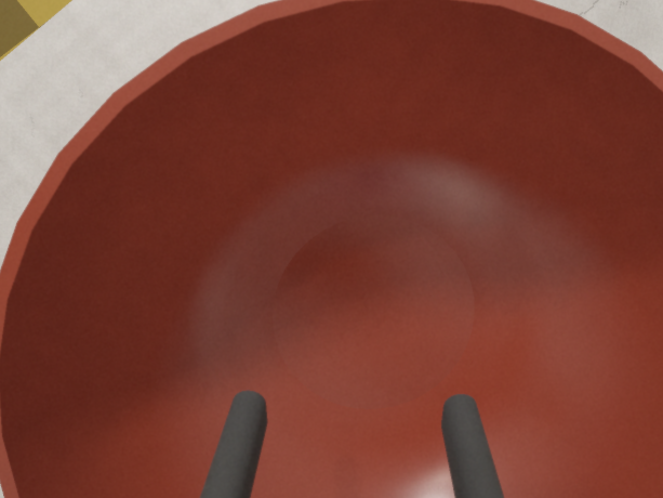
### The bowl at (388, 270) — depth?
17cm

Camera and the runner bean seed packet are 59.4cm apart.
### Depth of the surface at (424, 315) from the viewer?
17.4cm

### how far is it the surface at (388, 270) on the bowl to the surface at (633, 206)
7.8cm

